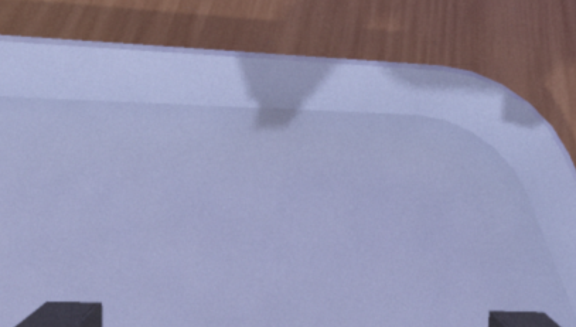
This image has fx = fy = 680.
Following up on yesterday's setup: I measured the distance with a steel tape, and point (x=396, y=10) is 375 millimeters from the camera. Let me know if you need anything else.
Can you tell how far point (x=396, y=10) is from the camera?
You said it's 375 millimeters.
